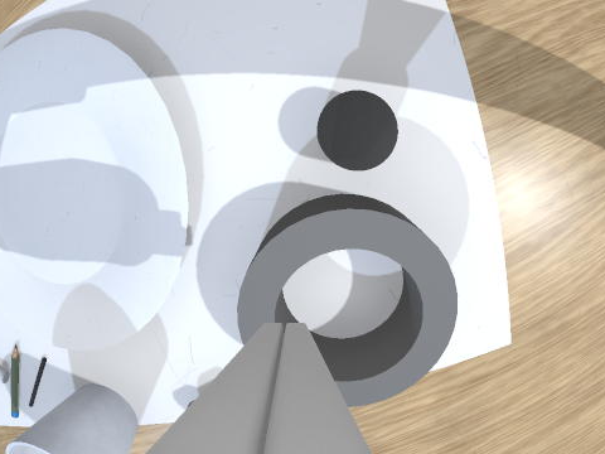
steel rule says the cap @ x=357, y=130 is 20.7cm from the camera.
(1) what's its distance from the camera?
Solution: 20.7cm
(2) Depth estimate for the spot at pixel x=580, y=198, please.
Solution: 24.5cm
